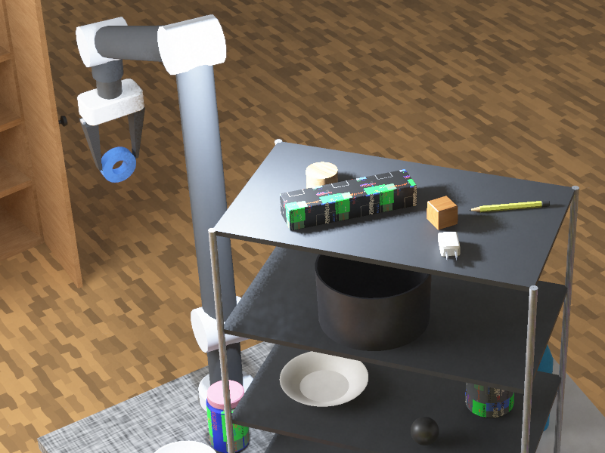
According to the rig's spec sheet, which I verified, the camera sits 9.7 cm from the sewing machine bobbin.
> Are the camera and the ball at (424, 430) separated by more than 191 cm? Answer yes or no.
yes
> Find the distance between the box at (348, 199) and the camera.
215 cm
